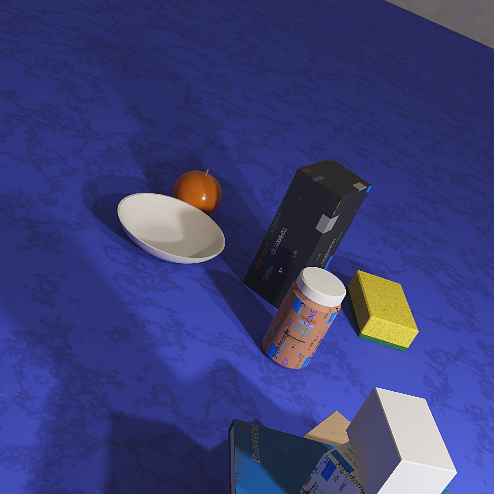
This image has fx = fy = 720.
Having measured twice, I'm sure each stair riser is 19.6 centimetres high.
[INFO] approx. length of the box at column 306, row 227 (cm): 19.8
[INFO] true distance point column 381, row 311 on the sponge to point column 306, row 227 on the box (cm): 16.8
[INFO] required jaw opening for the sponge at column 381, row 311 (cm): 9.7
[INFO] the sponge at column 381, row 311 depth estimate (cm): 95.2
